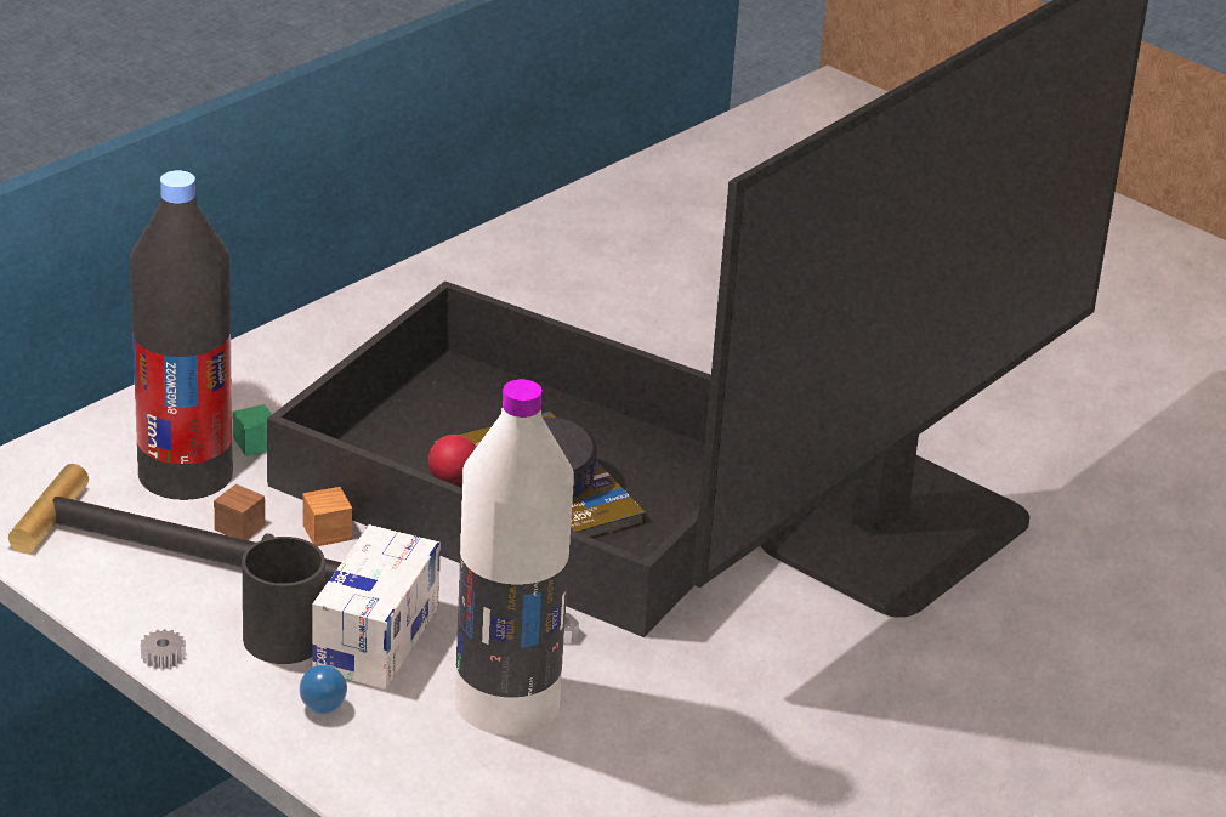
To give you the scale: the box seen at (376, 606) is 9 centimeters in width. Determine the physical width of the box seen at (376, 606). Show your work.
Physical span ≈ 9.0 cm (your figure)
There's nothing to calculate: the width is 9.0 cm.
